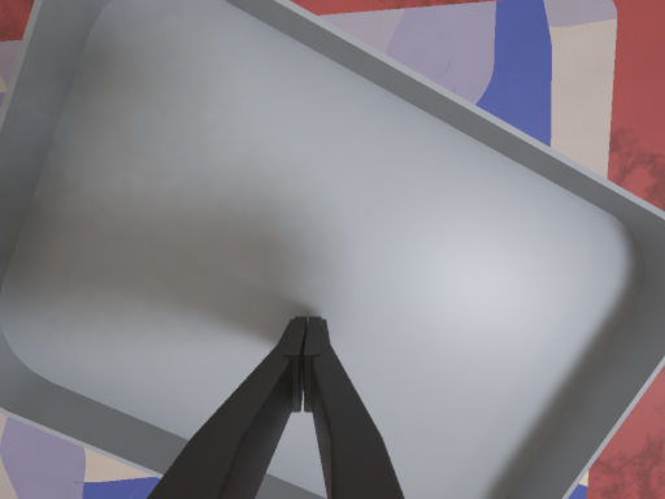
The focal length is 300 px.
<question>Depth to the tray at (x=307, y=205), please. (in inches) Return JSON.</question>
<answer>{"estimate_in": 5.6}</answer>
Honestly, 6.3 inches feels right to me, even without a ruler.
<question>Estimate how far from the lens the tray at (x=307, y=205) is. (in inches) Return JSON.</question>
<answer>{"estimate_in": 5.6}</answer>
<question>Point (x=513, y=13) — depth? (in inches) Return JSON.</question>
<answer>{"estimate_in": 5.2}</answer>
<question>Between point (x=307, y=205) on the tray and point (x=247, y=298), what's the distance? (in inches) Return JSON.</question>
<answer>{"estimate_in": 2.1}</answer>
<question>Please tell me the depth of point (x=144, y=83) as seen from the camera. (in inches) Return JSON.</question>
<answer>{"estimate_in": 5.3}</answer>
